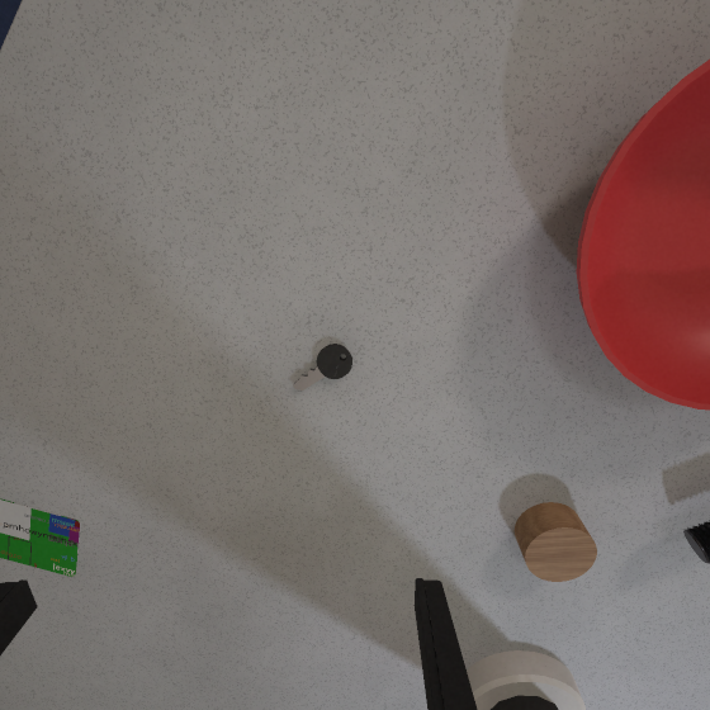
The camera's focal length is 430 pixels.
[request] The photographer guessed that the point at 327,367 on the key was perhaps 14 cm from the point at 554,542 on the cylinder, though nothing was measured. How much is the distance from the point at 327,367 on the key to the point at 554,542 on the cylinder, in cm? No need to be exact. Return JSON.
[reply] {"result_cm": 17}
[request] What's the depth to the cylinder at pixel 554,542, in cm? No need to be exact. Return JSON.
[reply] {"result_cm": 26}
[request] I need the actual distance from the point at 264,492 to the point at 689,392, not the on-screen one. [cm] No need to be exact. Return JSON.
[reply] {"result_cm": 24}
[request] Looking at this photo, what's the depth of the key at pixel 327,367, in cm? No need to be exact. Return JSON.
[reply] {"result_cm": 25}
